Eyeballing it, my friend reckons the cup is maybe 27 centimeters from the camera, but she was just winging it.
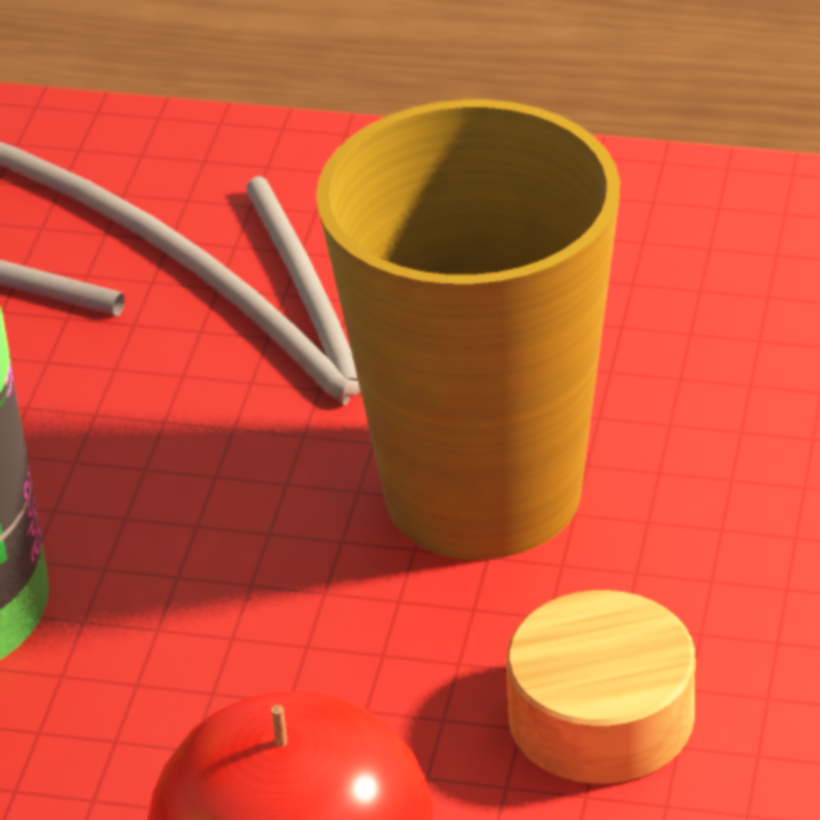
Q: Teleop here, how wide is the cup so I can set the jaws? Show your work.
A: Depth: about 75.9 cm
Edges: (353, 356), (605, 299)
Apparent size = sqrt((605 - 353)^2 + (356 - 299)^2) = 258 px
Focal length: about 3200 px
True size = depth * apparent size / focal length = 75.9 * 258 / 3200 = 6.1 cm
